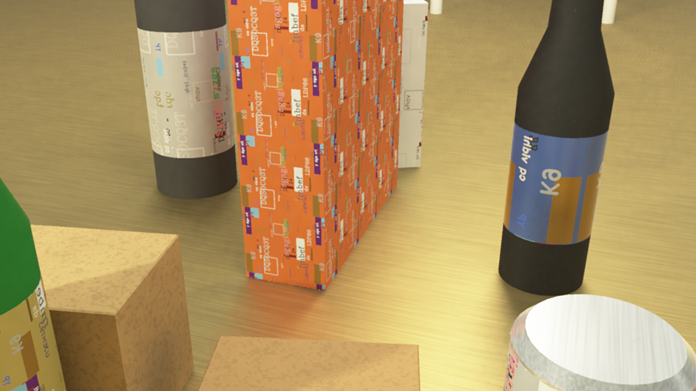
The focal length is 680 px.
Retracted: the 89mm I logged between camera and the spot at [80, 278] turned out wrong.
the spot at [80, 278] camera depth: 317mm.
